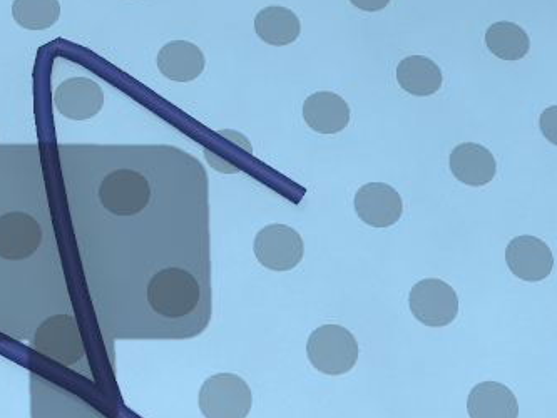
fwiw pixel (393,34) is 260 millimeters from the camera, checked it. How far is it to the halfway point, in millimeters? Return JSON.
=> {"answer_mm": 130}
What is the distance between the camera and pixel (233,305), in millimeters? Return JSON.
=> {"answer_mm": 222}
